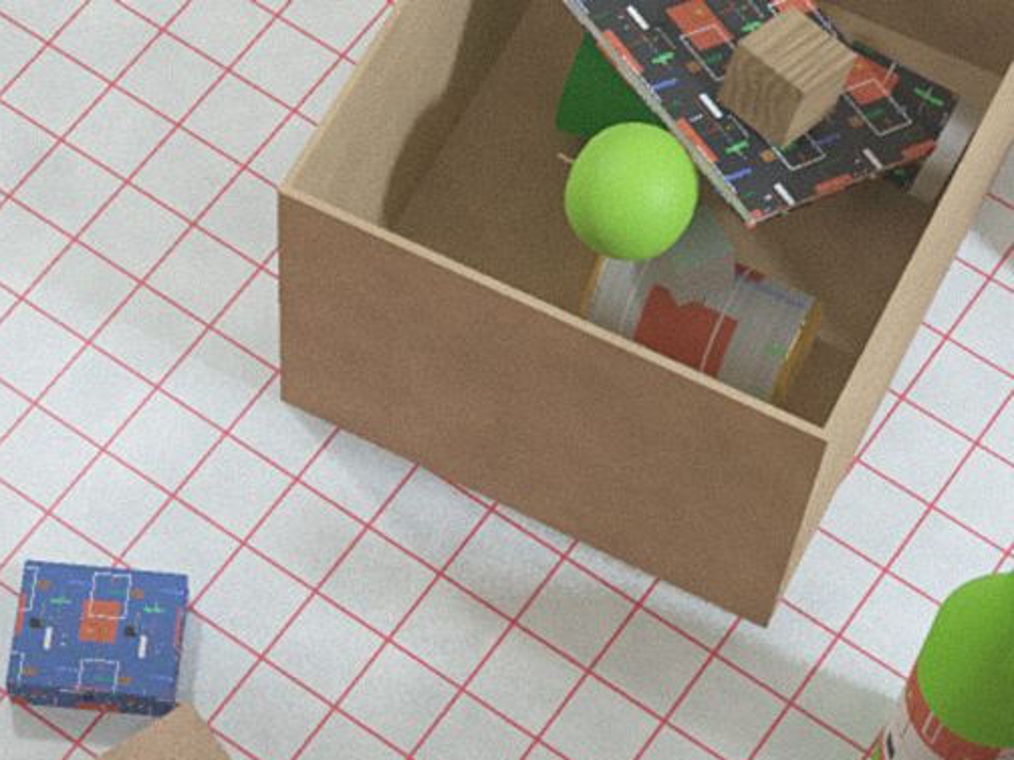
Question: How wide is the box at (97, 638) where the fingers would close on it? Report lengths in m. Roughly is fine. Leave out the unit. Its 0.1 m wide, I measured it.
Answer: 0.1

